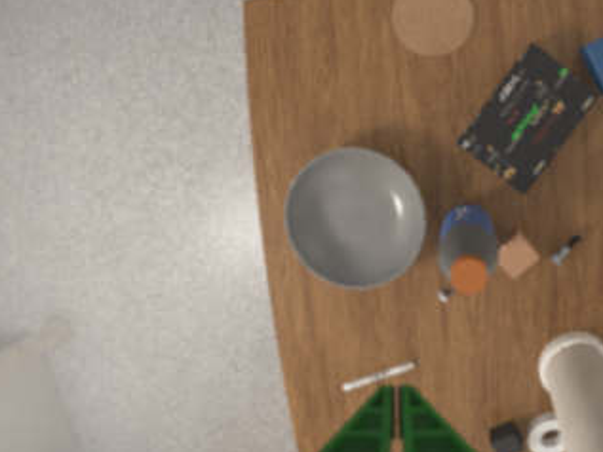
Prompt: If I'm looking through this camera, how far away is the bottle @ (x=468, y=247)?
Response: ~383 mm

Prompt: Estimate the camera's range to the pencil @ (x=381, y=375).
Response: ~594 mm

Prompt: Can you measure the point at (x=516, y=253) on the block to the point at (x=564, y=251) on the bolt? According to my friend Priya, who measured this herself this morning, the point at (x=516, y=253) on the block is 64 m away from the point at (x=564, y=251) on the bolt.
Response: Roughly 64 mm. The 64 m figure must have the wrong number or unit.

